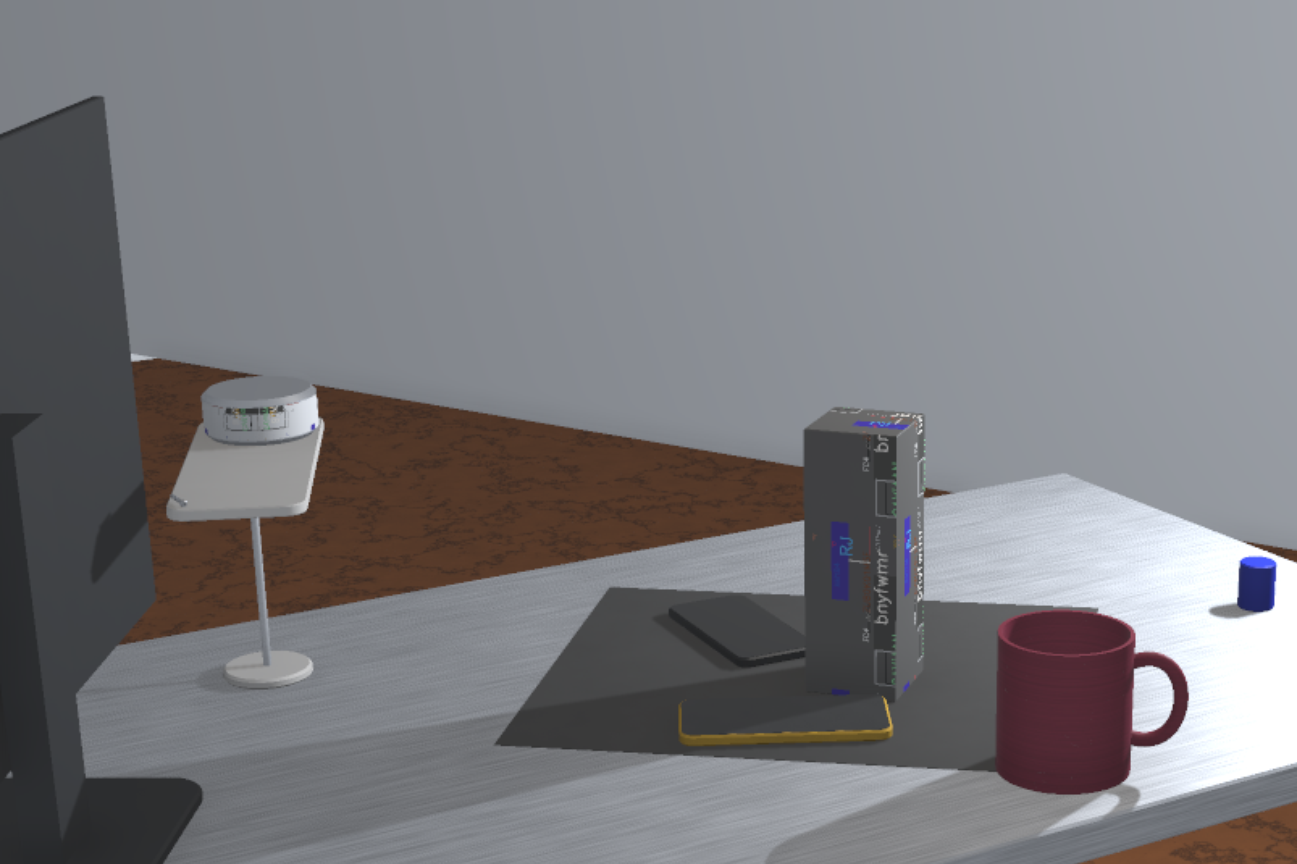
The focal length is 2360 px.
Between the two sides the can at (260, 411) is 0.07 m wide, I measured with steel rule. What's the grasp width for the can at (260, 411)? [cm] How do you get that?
Real span ~ 7.0 cm (your figure)
So the width is 7.0 cm.
